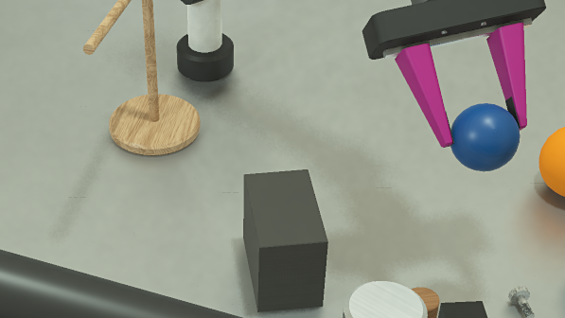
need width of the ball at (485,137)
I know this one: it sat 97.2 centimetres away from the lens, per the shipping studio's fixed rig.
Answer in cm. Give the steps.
Depth = 97.2 cm (as stated)
Edge pixels: (452, 137), (519, 137)
Span in the image = 519 - 452 = 67 px
Focal length ≈ 1080 px
Real span = depth · span in the image / focal length = 97.2 · 67 / 1080 = 6.0 cm
